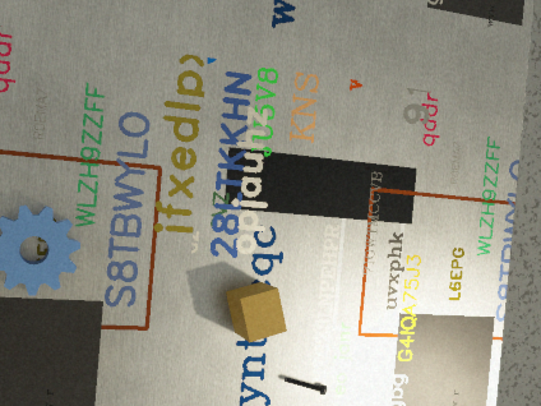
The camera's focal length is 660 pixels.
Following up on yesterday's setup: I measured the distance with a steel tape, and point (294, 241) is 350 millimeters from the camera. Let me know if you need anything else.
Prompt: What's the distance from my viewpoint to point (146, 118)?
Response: Depth: 320 millimeters.

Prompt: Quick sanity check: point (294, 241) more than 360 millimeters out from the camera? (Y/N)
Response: N

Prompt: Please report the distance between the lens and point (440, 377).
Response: The depth is 385 millimeters.

